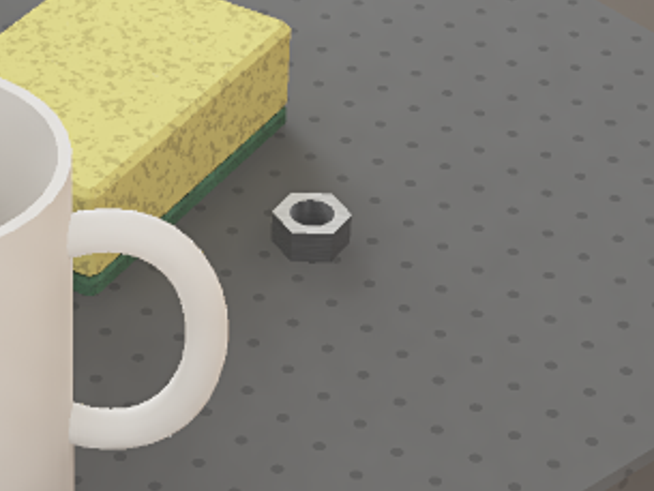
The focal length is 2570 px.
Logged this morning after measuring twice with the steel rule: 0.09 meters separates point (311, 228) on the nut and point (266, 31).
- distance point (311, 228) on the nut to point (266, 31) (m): 0.09
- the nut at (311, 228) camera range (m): 0.94
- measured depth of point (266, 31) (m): 0.98
